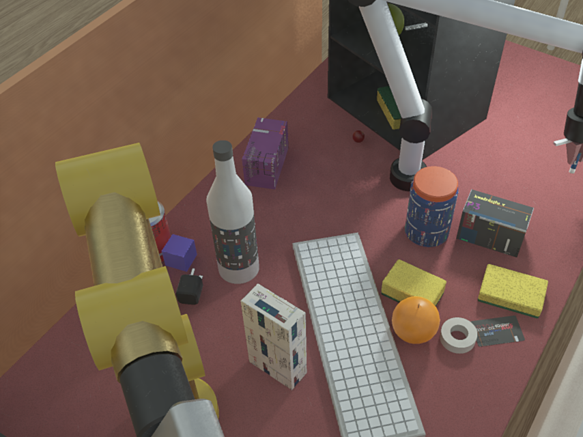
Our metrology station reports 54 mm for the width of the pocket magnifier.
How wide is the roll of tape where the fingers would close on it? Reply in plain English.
For the roll of tape, the width is 62 mm.

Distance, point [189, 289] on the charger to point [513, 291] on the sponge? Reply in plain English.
The vector from point [189, 289] on the charger to point [513, 291] on the sponge has a length of 580 mm.

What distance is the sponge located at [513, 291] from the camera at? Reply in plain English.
The scene depth at the sponge located at [513, 291] is 1283 mm.

